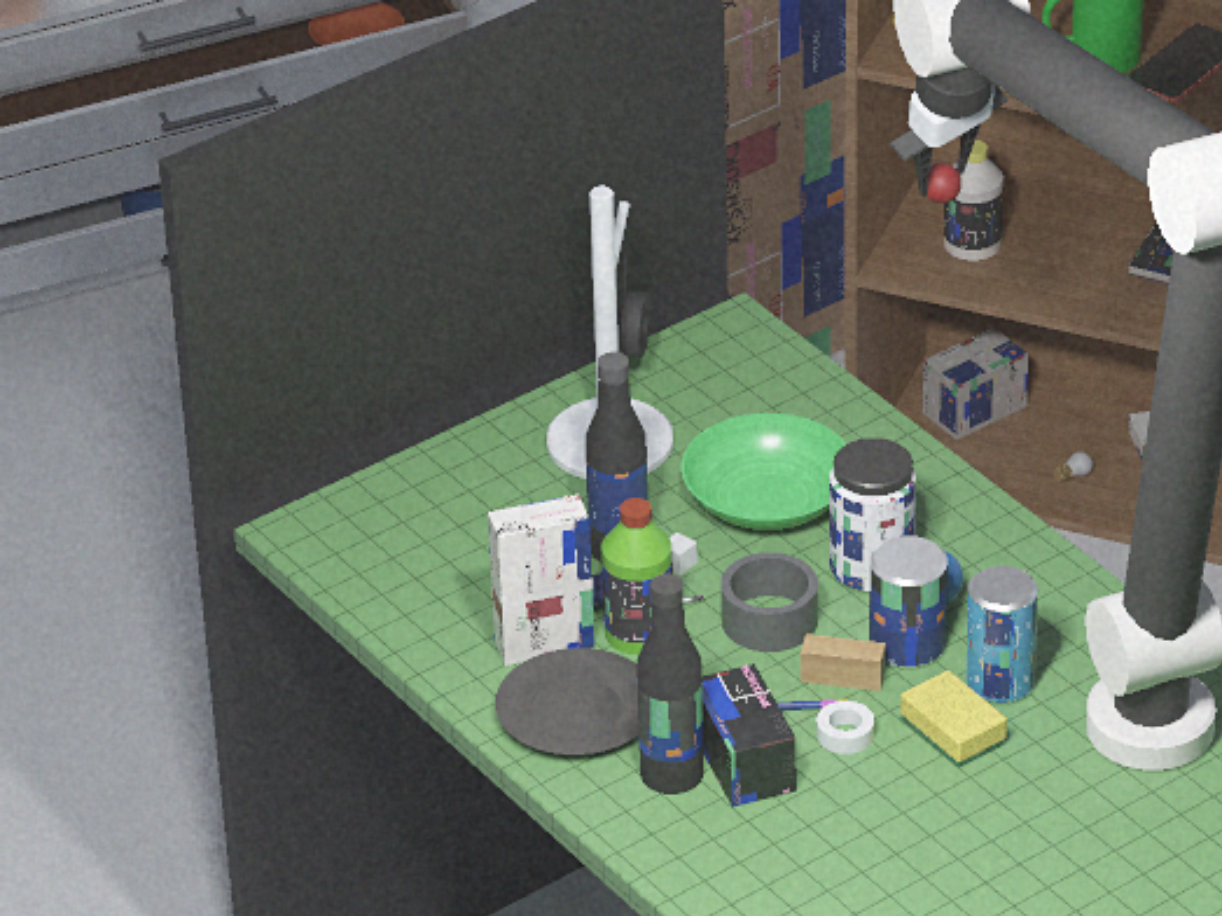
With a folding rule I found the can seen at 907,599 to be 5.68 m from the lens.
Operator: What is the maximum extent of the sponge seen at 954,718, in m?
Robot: 0.11 m
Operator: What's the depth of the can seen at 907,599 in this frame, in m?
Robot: 5.68 m
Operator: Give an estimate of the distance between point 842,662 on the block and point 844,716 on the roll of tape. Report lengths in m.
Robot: 0.07 m
